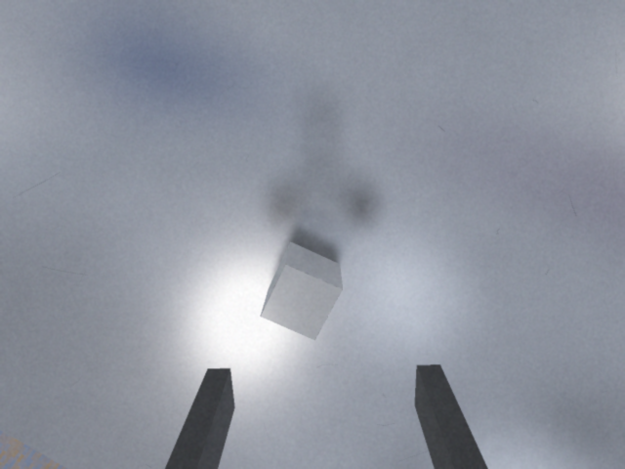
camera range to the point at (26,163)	0.219 metres
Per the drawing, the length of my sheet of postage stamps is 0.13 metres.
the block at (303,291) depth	0.201 metres
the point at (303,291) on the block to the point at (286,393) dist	0.094 metres
